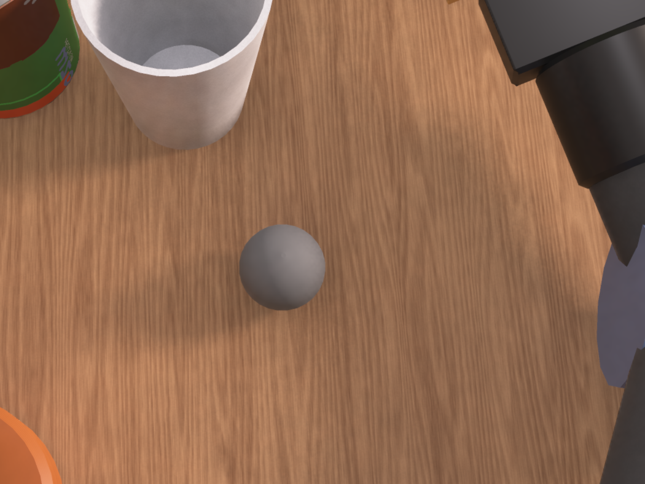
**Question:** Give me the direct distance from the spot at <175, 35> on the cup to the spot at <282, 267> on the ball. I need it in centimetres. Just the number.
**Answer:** 14

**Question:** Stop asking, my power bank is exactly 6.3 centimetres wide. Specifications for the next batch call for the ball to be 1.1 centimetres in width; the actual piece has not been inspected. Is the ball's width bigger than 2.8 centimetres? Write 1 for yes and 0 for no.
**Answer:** 1

